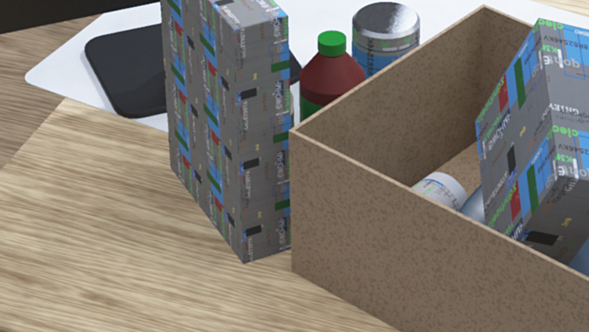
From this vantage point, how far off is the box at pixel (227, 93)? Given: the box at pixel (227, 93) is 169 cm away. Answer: 169 cm
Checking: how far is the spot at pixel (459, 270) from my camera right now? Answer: 161 cm
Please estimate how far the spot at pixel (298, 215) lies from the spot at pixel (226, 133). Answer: 9 cm
